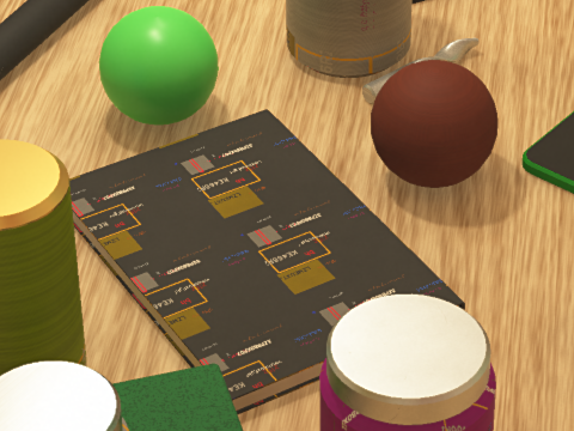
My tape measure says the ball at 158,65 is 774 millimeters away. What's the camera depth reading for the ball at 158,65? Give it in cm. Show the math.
Depth ≈ 77.4 cm (from the question)
So the depth is 77.4 cm.
